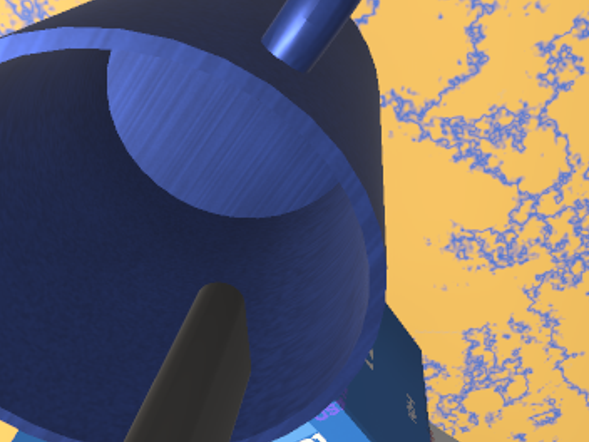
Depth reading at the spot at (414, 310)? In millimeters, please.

228 mm

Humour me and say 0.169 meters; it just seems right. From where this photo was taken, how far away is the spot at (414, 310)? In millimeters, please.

228 mm

